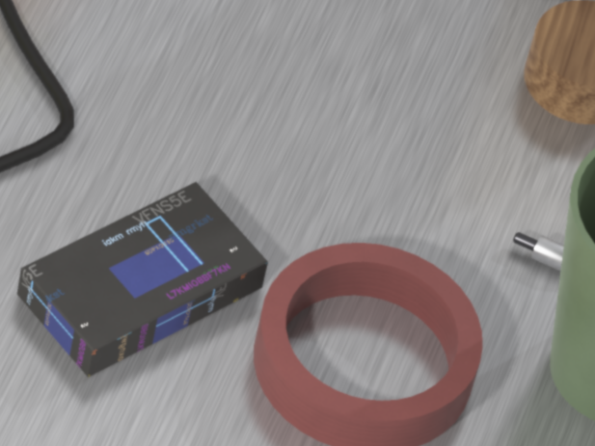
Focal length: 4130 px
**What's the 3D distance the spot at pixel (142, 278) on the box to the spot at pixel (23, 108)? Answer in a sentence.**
The distance is about 0.12m.

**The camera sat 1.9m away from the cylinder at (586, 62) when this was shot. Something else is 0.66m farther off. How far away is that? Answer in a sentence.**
Going by the figure you gave, it's 2.56m.

